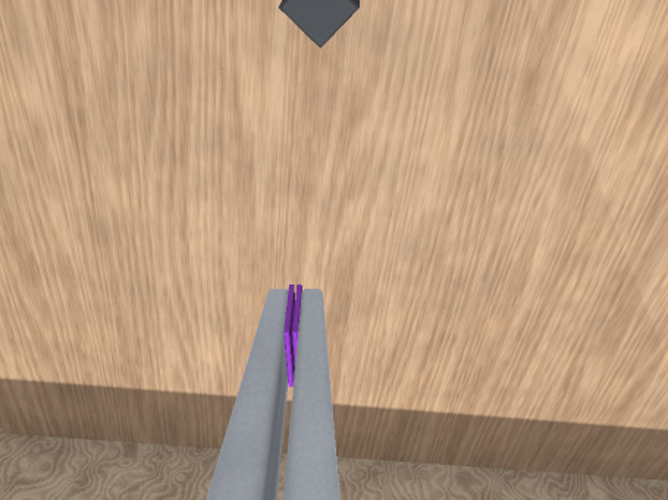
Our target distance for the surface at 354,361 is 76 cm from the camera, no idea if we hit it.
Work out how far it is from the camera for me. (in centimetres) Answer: roughly 59.7 cm
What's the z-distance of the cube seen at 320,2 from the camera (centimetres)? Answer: roughly 34.6 cm
